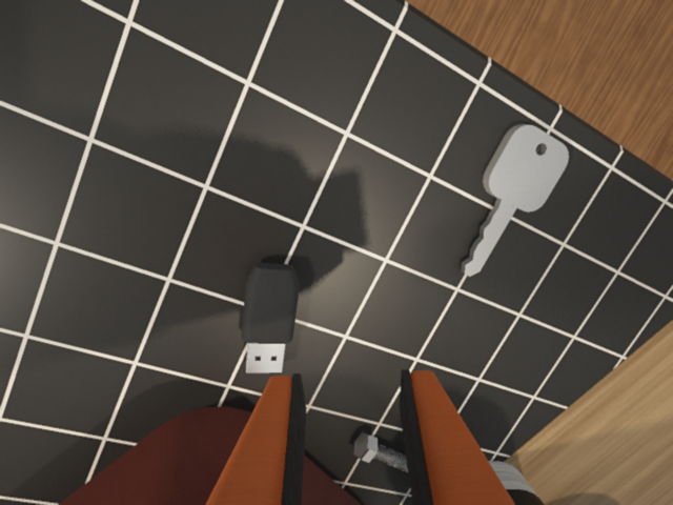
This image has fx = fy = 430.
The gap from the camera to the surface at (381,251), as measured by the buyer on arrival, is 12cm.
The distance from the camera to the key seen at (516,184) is 11.9cm.
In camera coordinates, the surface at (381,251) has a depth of 12cm.
